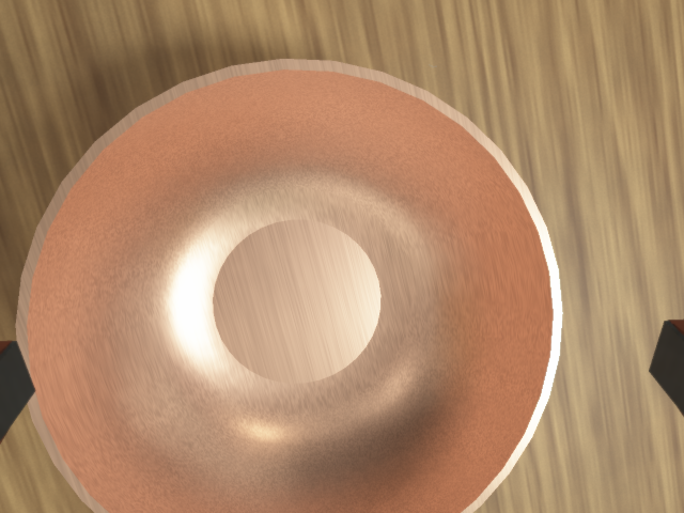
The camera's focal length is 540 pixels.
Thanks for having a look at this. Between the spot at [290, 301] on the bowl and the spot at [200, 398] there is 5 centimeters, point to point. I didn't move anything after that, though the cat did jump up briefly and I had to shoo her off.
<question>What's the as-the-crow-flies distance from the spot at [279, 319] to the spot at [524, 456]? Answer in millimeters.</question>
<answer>128</answer>
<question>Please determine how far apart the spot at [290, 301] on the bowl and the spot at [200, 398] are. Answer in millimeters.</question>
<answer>50</answer>
